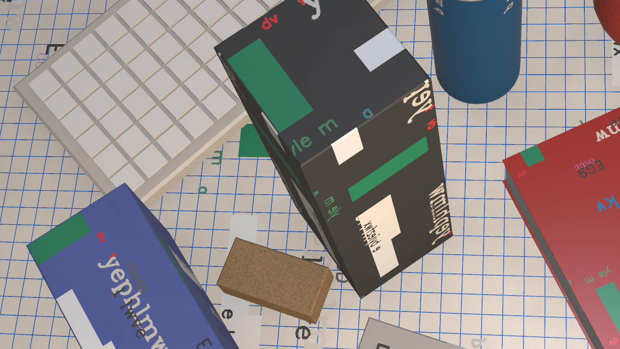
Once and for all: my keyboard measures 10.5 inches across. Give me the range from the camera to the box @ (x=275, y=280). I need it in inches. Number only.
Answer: 25.2
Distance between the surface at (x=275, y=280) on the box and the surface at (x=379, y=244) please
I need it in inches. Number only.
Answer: 3.2
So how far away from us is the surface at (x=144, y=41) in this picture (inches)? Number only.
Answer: 28.5
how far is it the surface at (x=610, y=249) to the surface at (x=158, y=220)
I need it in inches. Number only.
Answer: 10.9
